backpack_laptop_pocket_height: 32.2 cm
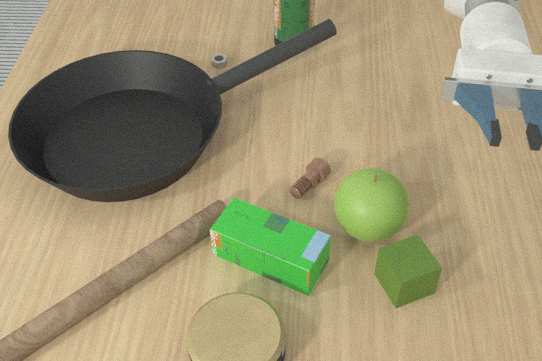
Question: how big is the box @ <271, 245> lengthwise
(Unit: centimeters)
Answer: 11.3 cm.

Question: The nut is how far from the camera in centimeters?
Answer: 86.5 cm.

